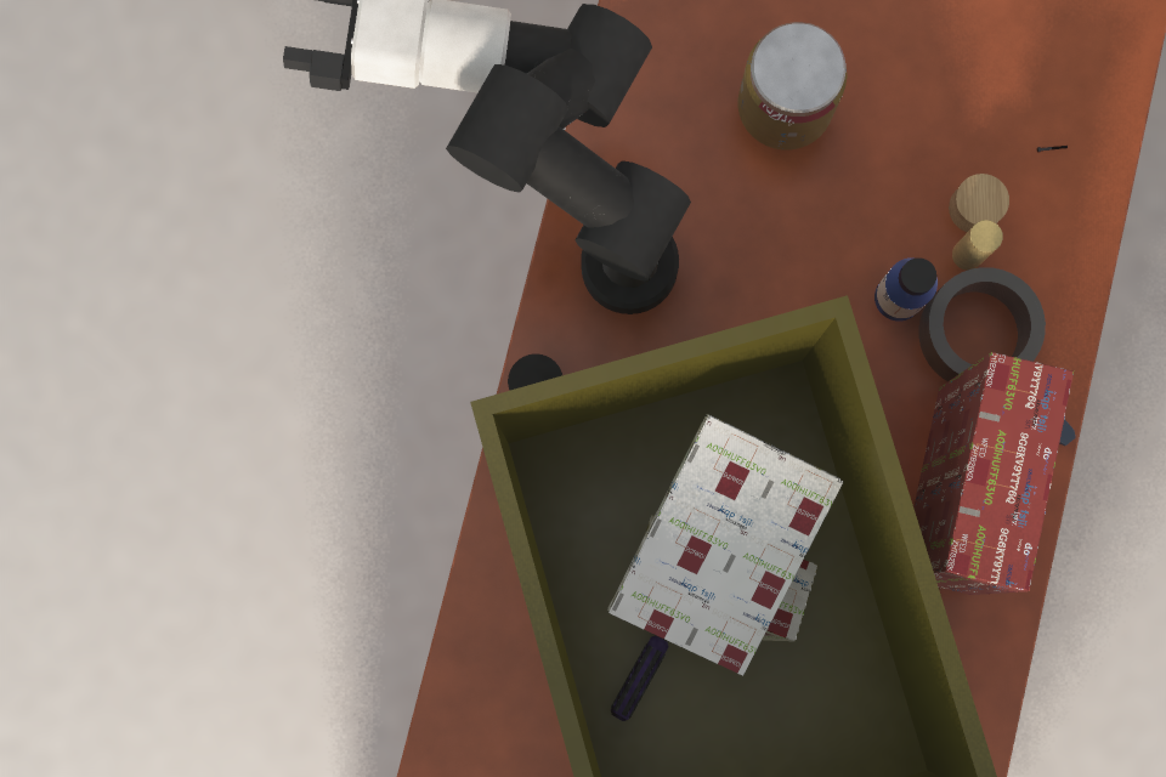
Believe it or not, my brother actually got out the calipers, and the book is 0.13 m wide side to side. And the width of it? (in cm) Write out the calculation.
Actual size ≈ 13.0 cm (from the question)
Answer: 13.0 cm
